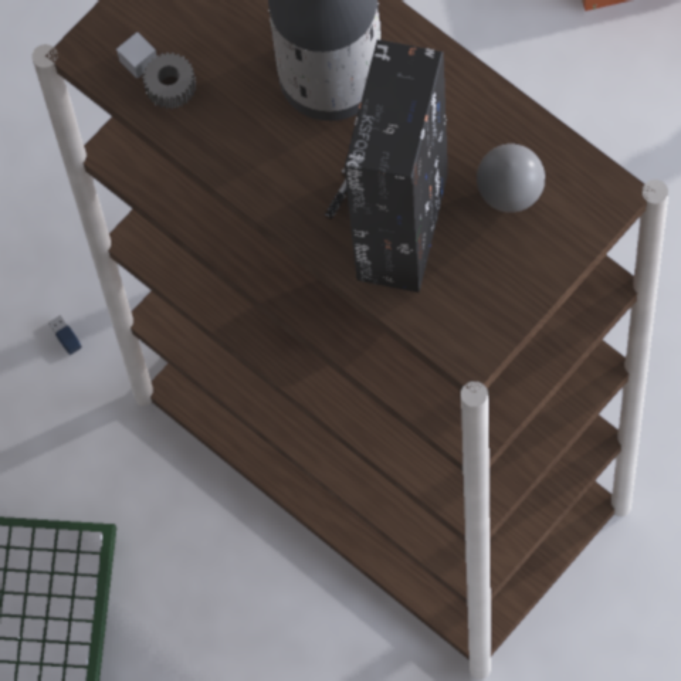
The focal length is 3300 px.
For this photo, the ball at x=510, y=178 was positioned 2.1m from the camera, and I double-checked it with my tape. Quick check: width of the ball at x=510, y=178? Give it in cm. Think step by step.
Distance = 210.0 cm, as given
Endpoints: (477, 178), (544, 178)
Apparent span = 544 - 477 = 67 px
True span = distance * apparent span / focal length = 210.0 * 67 / 3300 = 4.3 cm
